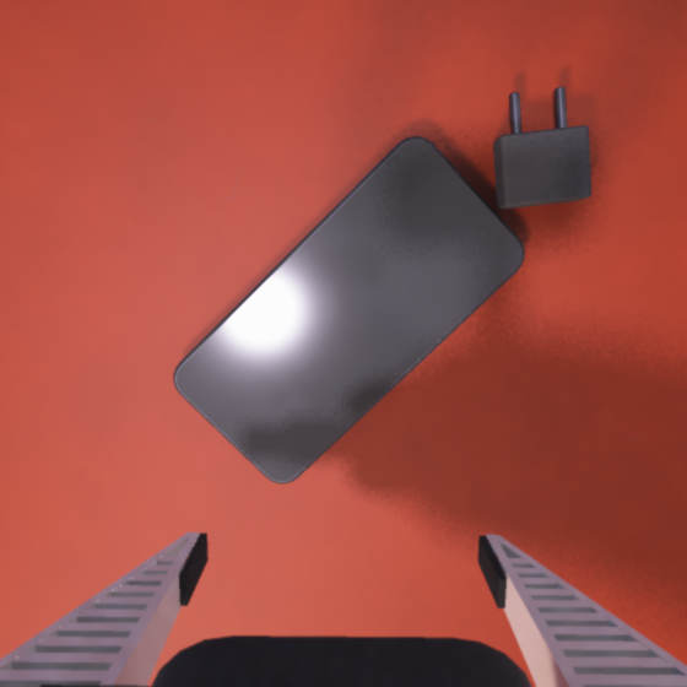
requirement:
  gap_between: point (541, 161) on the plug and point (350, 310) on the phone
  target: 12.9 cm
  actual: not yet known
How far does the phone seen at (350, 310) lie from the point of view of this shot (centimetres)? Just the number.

23.4

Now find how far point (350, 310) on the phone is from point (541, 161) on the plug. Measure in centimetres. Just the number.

10

